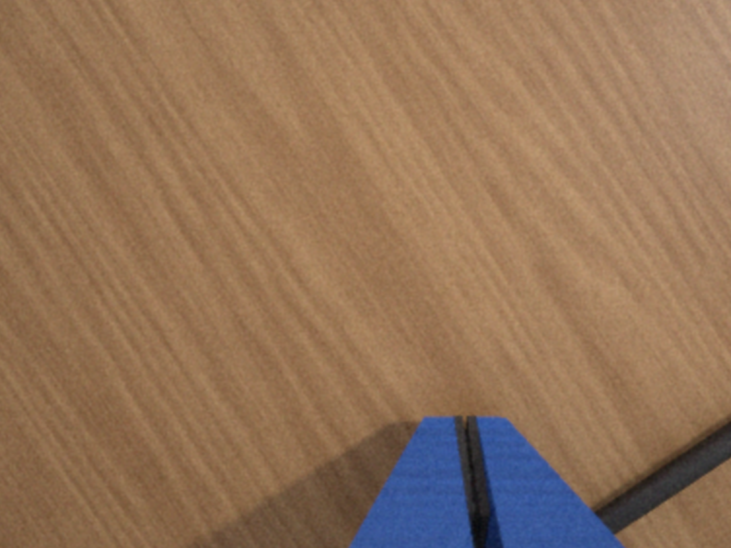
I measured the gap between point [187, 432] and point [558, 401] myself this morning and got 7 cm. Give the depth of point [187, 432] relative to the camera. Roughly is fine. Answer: 11 cm
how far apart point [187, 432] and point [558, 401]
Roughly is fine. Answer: 7 cm
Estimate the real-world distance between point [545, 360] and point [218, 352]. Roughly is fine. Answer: 6 cm
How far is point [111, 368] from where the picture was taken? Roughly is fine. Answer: 11 cm
